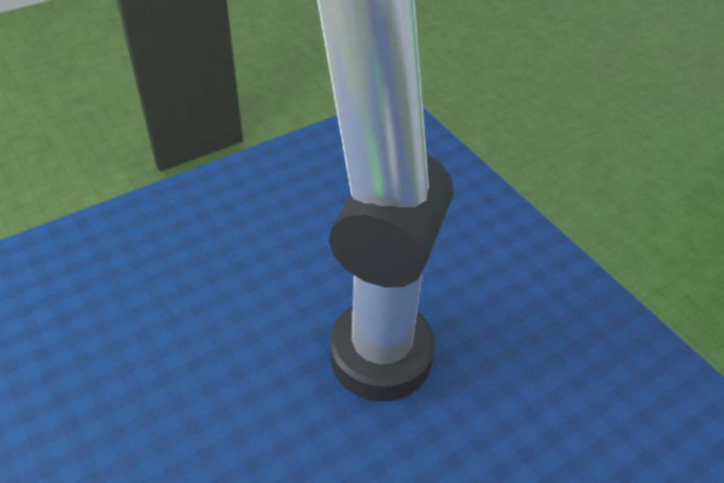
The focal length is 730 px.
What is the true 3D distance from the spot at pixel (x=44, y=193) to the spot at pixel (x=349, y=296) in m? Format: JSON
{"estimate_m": 1.702}
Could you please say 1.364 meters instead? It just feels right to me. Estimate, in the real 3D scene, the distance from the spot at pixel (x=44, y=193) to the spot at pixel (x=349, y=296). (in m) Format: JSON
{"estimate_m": 1.702}
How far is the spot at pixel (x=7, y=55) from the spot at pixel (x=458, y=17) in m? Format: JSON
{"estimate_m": 1.71}
